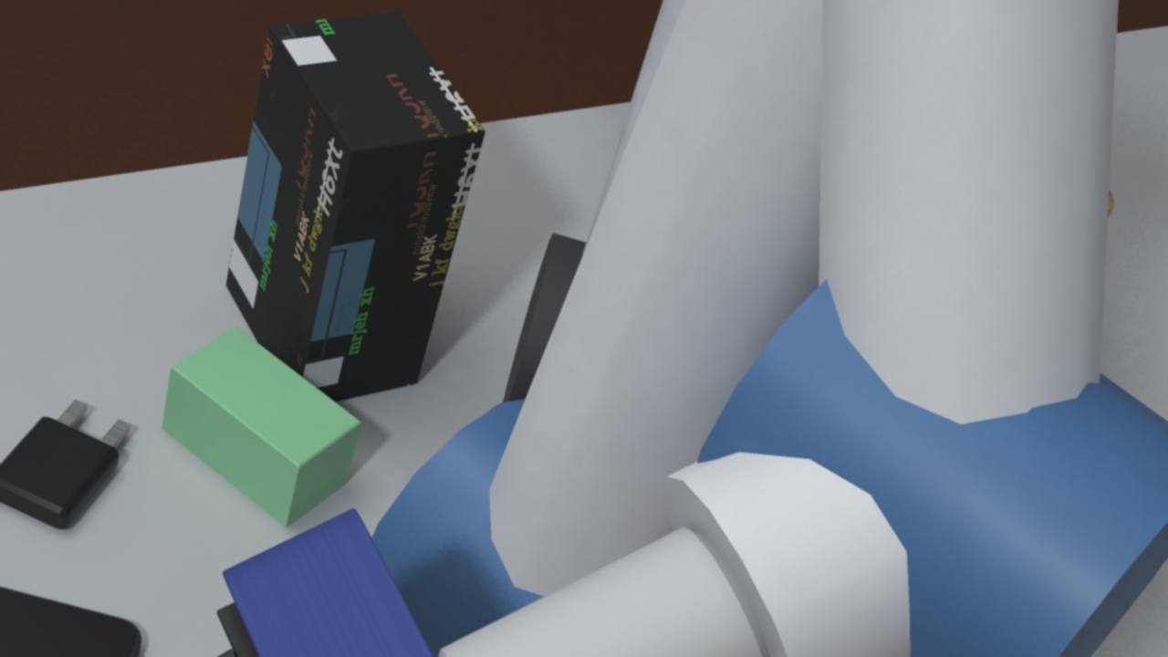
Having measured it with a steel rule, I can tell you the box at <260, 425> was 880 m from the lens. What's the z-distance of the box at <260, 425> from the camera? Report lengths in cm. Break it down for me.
880 m can't be right, so I'll go by the picture.
Real span ≈ 9.1 cm
Opposite edges: (180, 361), (339, 487)
Span in the image = √((339 − 180)² + (487 − 361)²) = 203 px
Focal length ≈ 1960 px
Depth = focal length × real span / span in the image = 1960 × 9.1 / 203 = 87.9 cm
